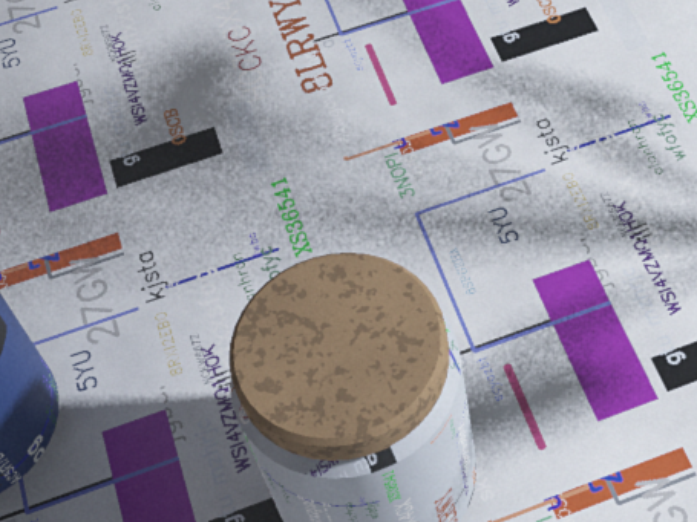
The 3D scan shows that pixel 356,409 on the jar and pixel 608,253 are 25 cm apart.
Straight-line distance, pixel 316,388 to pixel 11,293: 29 cm.
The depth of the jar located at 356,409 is 62 cm.
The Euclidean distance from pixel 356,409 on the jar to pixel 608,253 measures 25 cm.
